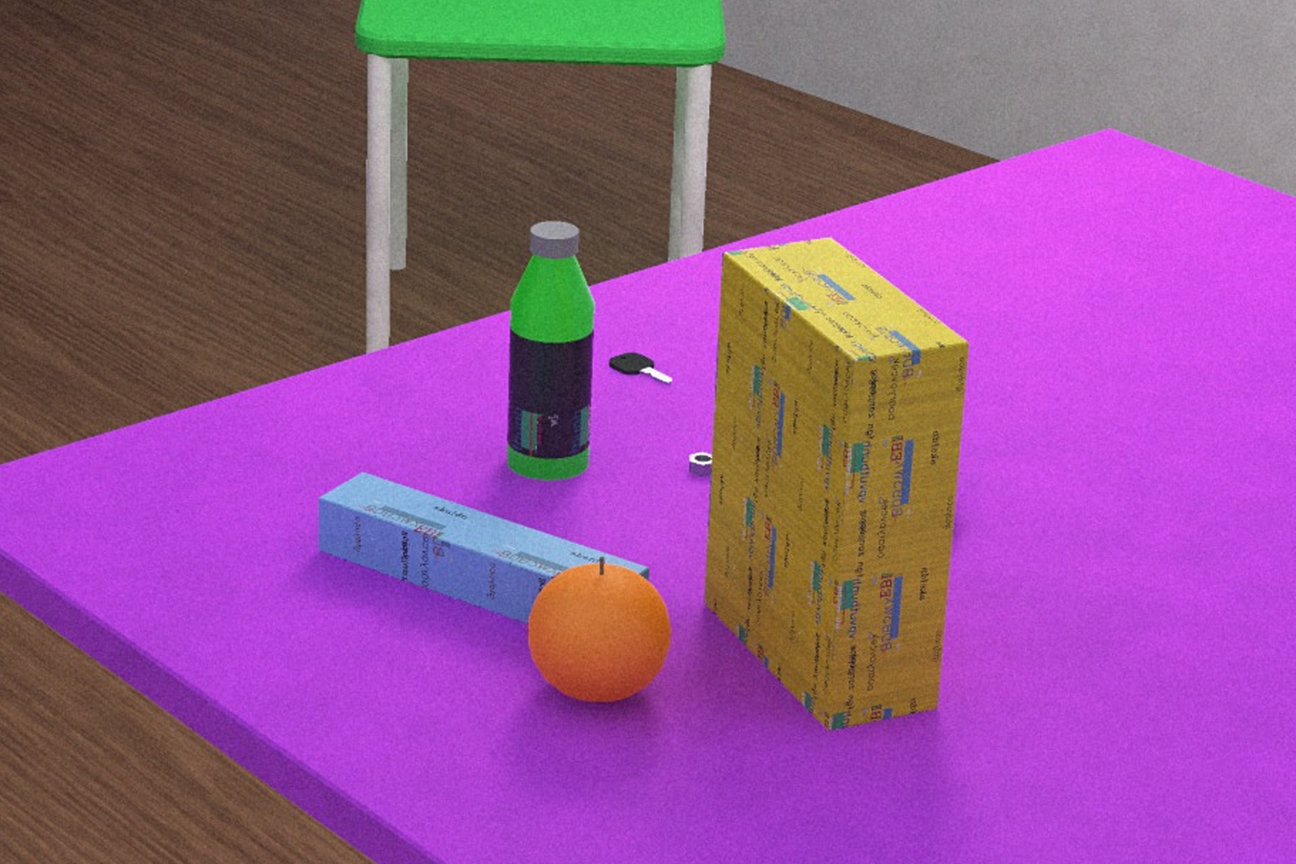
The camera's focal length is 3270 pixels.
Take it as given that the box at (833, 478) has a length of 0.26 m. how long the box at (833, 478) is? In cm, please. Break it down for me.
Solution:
True size ~ 26.0 cm (given)
No estimate is needed, so the answer is 26.0 cm.
